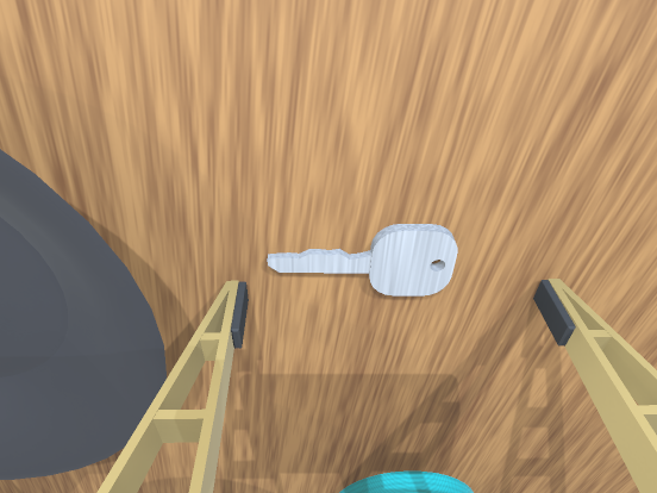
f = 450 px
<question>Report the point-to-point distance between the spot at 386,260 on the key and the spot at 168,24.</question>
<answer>74 millimeters</answer>
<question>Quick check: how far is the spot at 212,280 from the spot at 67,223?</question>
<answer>44 millimeters</answer>
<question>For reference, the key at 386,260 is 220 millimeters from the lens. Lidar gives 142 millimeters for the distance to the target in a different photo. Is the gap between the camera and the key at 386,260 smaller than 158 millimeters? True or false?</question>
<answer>false</answer>
